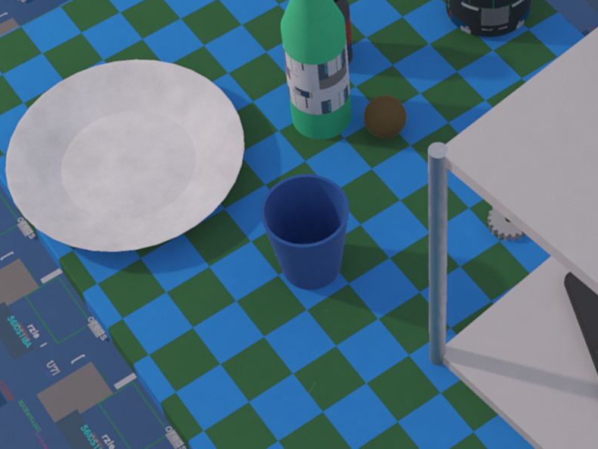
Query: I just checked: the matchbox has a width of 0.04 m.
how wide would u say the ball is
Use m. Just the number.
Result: 0.04
